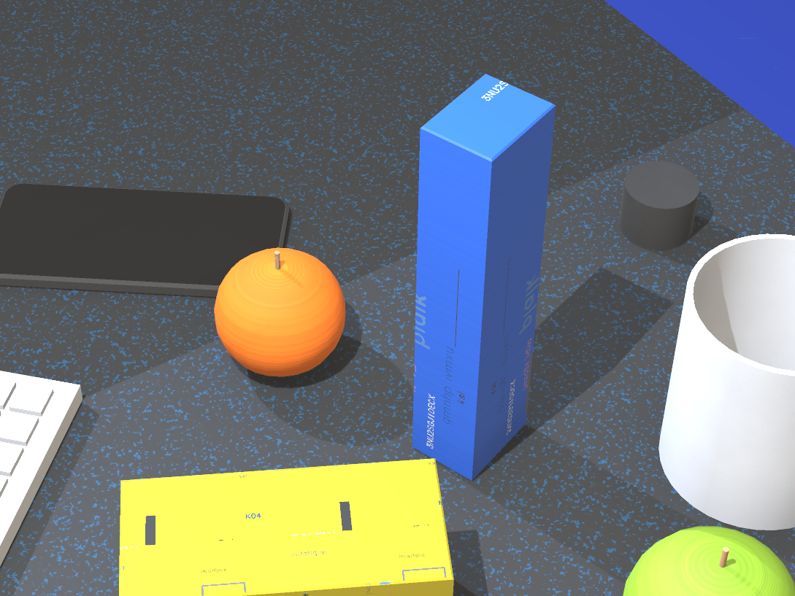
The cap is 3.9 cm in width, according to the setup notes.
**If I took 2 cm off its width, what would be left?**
1.9 cm

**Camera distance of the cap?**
91 cm

